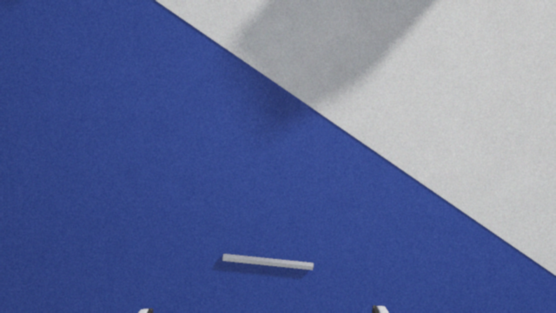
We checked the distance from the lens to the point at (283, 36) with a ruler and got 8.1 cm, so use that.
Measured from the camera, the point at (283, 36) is 8.1 cm away.
